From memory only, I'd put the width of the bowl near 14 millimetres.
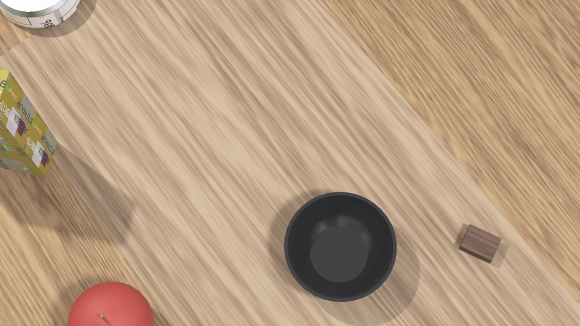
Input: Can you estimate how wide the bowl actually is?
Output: Somewhere near 97 millimetres.
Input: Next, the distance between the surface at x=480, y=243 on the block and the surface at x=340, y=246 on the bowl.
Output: 124 millimetres or so.
